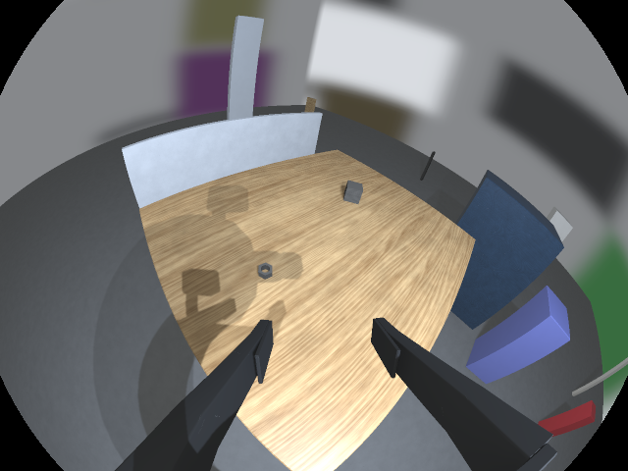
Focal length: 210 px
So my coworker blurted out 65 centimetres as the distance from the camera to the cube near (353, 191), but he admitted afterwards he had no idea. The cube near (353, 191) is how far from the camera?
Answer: 58.7 centimetres
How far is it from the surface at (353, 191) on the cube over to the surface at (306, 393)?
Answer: 50.2 centimetres
